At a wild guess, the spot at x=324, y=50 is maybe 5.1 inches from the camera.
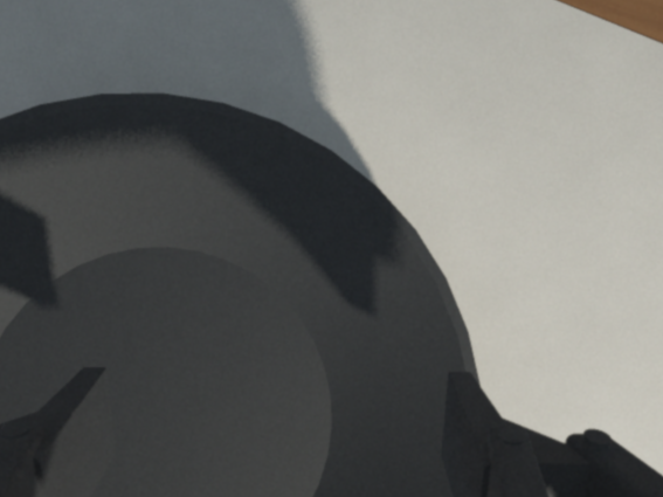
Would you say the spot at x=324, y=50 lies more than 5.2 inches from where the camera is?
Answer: yes
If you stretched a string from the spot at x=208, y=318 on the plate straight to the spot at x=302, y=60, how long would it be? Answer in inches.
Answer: 3.2
